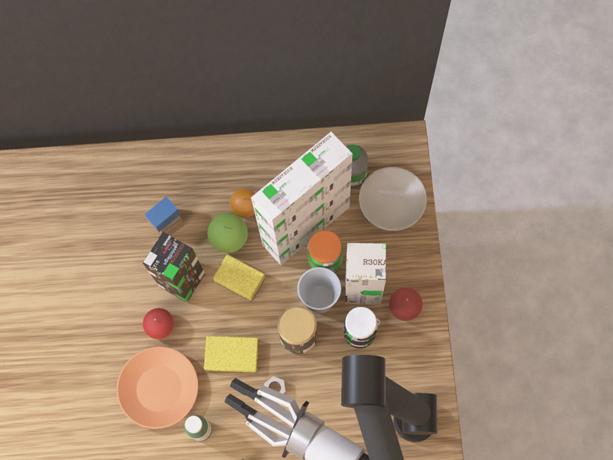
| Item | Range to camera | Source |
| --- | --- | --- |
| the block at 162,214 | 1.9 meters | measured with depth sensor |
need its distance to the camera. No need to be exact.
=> 1.9 meters.
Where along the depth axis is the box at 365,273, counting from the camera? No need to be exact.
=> Approx. 1.7 meters.
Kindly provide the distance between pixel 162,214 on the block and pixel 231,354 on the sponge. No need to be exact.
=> Approx. 0.3 meters.
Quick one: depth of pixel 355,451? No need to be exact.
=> Approx. 1.4 meters.
